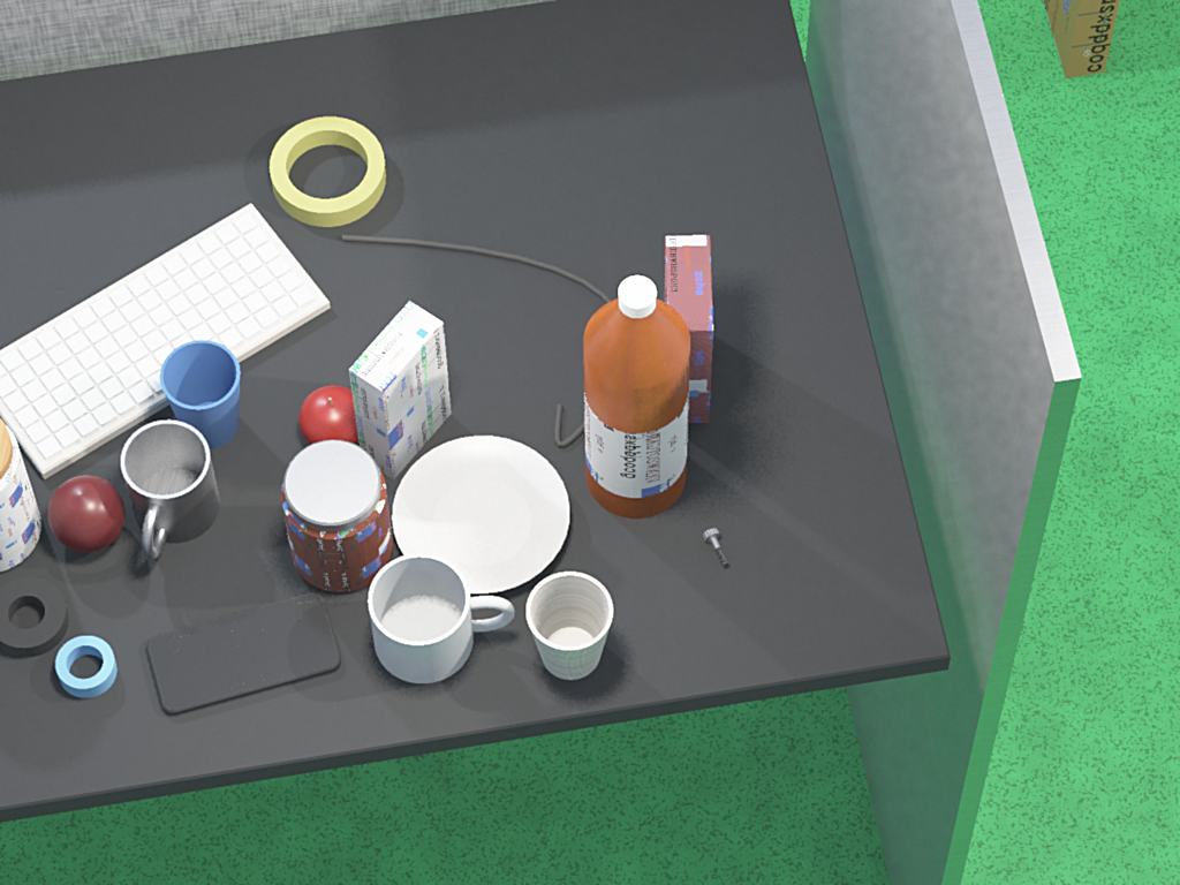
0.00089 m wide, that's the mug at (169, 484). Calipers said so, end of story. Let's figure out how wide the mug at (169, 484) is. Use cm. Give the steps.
0.00089 m can't be right, so I'll go by the picture.
Distance ≈ 293.3 cm
Edges: (129, 496), (213, 475)
Size in pixels = sqrt((213 - 129)^2 + (496 - 475)^2) = 87 px
Focal length ≈ 3430 px
Actual size = distance * size in pixels / focal length = 293.3 * 87 / 3430 = 7.4 cm
